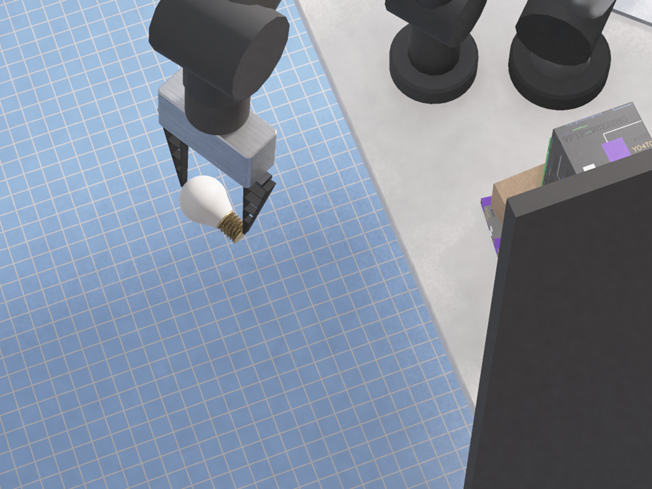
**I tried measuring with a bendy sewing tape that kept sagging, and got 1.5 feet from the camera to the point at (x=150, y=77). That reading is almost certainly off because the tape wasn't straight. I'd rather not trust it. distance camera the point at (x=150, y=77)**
10.6 feet.

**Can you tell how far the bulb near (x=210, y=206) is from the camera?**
5.9 feet.

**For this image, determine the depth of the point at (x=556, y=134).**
6.3 feet.

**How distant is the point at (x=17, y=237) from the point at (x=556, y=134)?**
4.7 feet.

